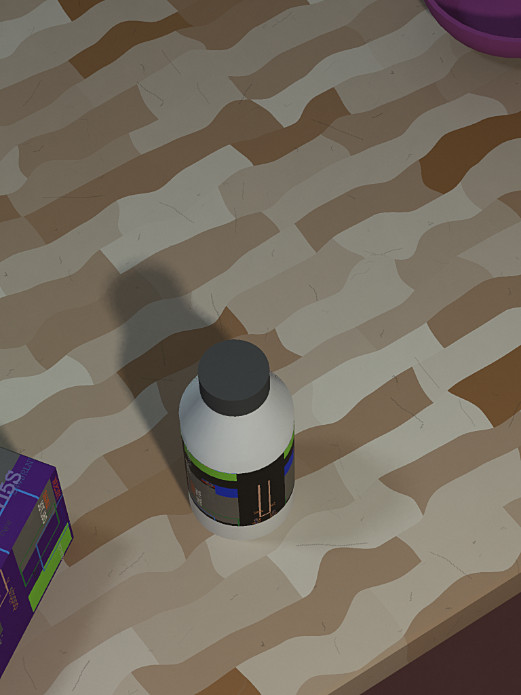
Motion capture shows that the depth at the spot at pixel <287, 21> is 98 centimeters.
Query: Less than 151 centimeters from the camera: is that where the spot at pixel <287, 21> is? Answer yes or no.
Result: yes
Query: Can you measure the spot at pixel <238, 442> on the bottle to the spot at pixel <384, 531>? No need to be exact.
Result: It comes to 11 centimeters.
